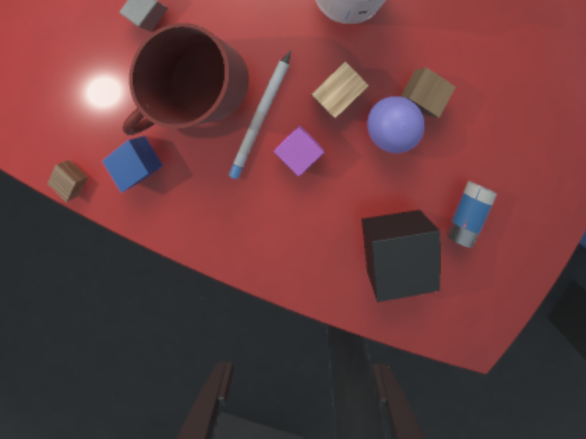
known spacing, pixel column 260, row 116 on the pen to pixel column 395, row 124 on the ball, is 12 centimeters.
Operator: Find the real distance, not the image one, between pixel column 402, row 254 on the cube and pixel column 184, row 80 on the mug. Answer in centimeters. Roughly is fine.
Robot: 25
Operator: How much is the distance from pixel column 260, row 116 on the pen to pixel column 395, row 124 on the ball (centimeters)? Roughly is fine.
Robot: 12
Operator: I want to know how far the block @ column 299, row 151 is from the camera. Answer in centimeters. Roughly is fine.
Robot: 29
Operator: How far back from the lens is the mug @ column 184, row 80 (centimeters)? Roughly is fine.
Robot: 30
